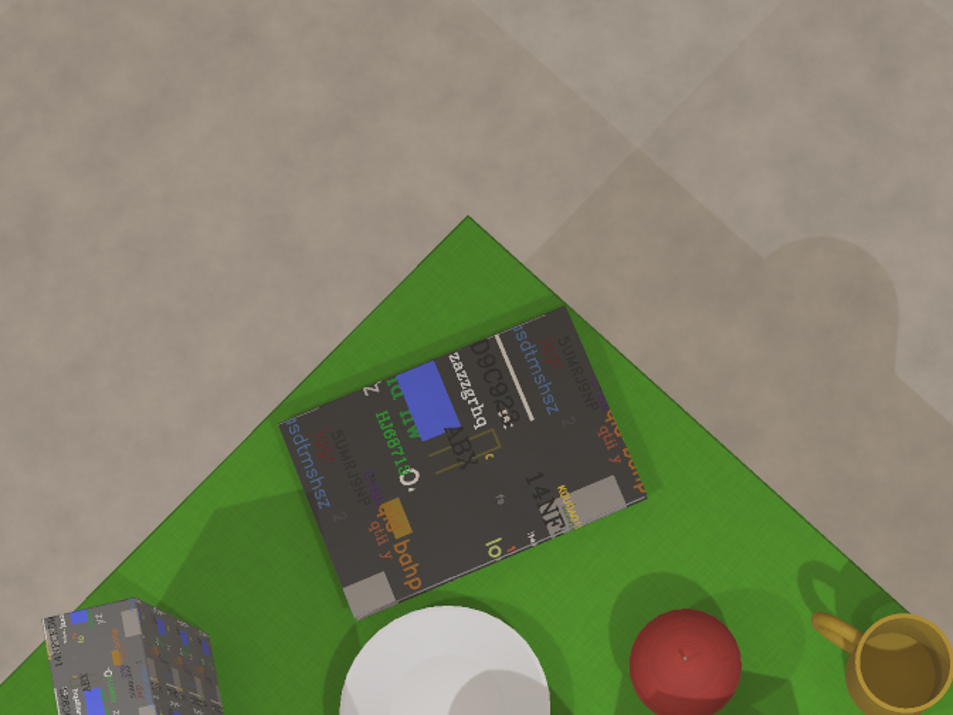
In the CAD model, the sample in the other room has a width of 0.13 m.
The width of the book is 0.16 m.
